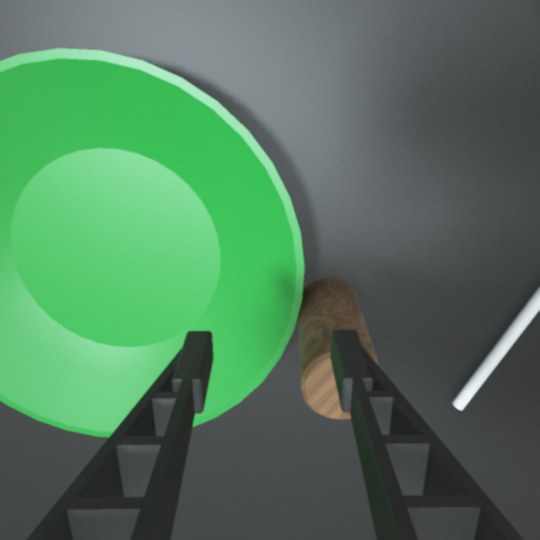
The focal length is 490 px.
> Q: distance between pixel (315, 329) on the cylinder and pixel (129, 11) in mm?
136 mm or so.
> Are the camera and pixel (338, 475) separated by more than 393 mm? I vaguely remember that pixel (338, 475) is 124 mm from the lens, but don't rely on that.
no
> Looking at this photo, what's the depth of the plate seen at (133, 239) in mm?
About 211 mm from the camera.
